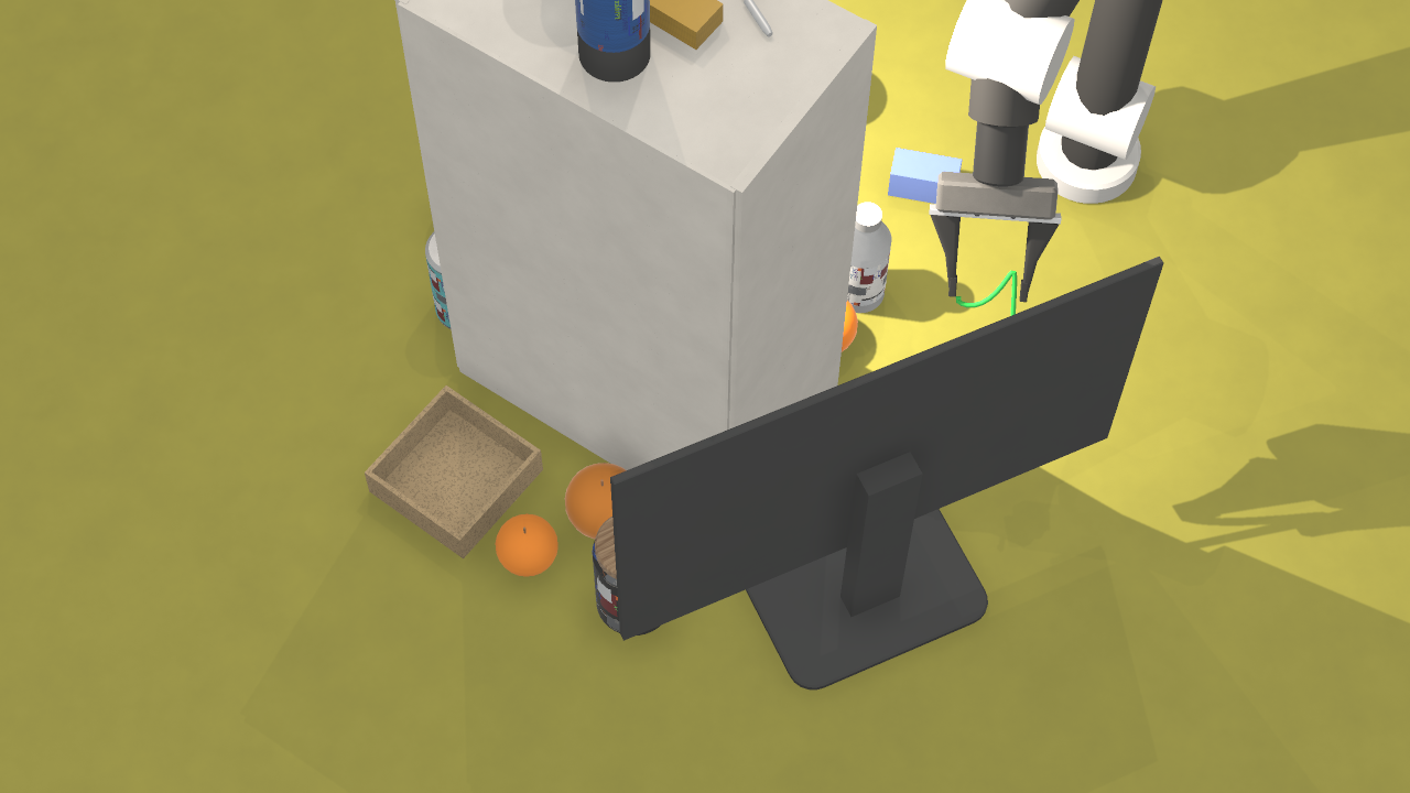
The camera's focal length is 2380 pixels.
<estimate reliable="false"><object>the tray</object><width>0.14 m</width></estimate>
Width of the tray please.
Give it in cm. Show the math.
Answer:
Depth ≈ 246.1 cm
Edge pixels: (406, 428), (503, 514)
Apparent size = √((503 - 406)² + (514 - 428)²) = 130 px
Physical size = depth · apparent size / focal length = 246.1 · 130 / 2380 = 13.4 cm
